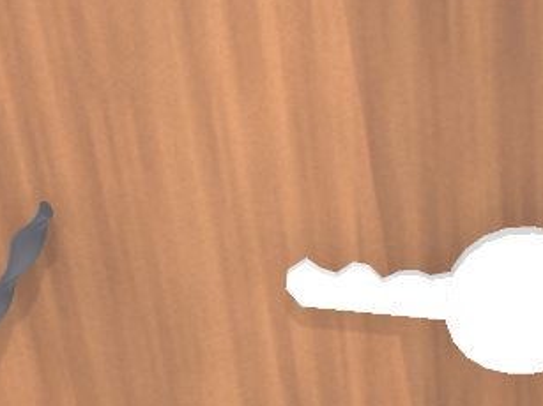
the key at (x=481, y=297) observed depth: 7 inches
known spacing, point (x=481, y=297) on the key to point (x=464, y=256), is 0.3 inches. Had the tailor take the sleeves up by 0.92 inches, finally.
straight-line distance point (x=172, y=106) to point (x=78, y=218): 1 inch
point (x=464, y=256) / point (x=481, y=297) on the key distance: 0.3 inches
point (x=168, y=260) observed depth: 6.8 inches
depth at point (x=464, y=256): 6.5 inches
